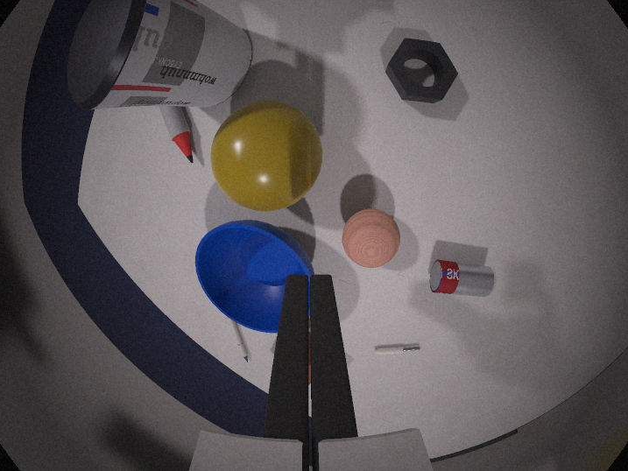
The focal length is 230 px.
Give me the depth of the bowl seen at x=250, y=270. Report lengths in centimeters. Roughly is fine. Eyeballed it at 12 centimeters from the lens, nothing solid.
21 centimeters
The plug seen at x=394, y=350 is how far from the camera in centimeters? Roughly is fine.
22 centimeters
